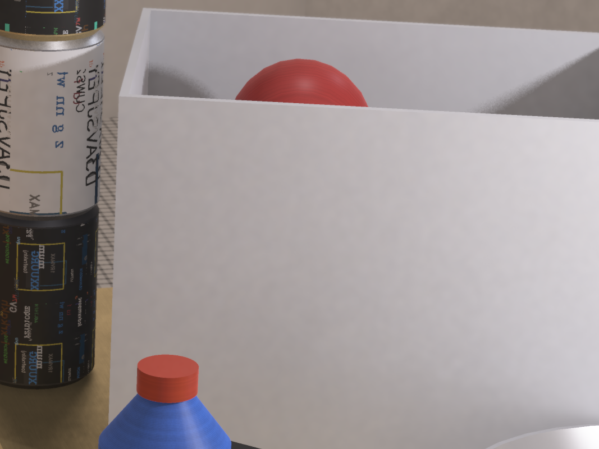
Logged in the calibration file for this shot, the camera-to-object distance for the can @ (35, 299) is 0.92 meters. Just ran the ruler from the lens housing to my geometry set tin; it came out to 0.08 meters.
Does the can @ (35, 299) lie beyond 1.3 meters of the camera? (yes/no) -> no
